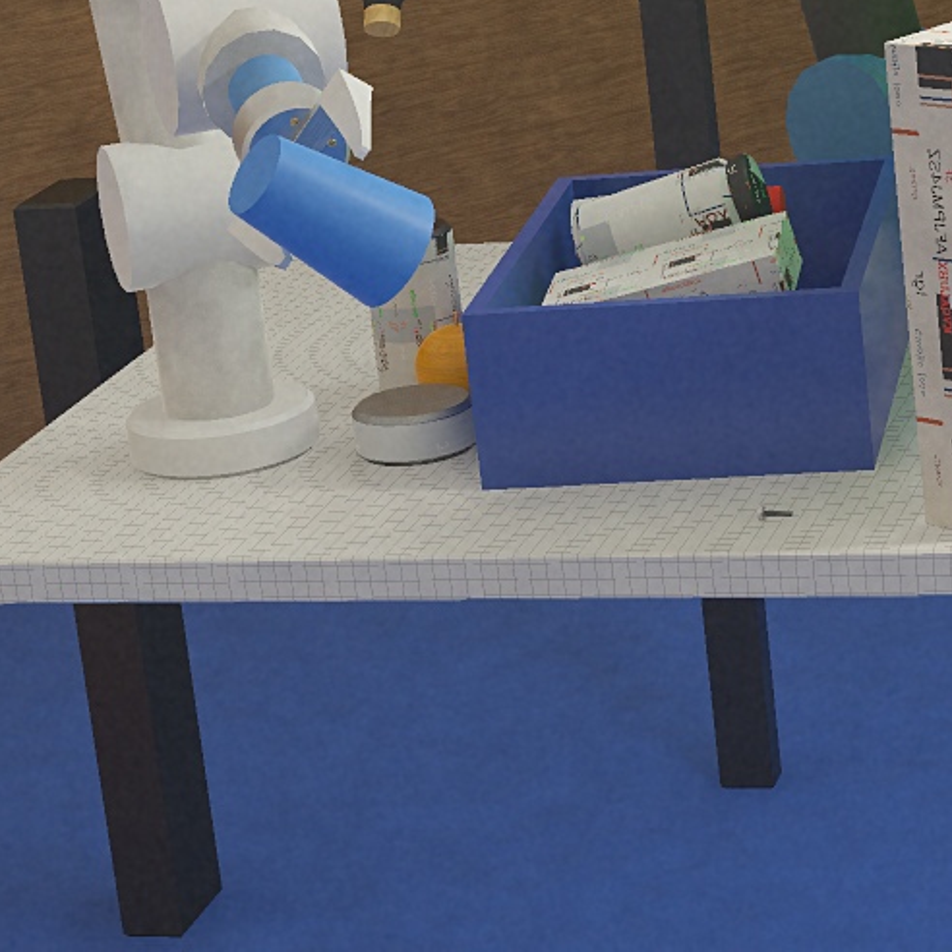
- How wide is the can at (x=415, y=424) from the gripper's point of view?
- 0.3 feet
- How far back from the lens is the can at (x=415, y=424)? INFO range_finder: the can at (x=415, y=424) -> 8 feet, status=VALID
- 8 feet
